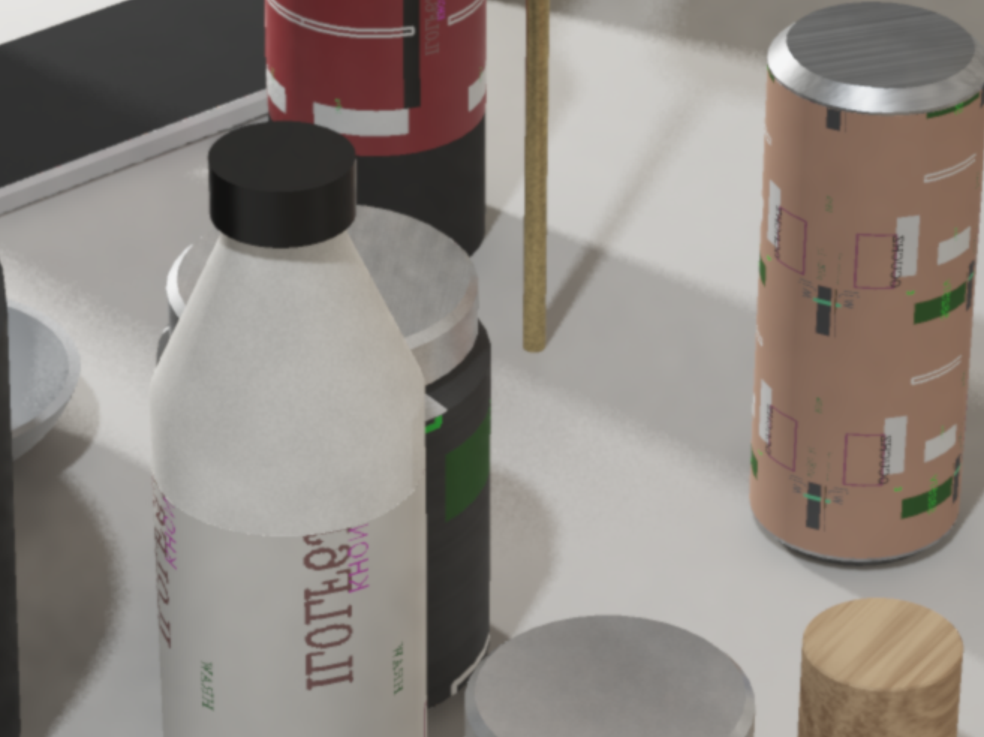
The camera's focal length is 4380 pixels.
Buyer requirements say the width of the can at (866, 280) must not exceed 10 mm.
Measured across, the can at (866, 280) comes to 52 mm.
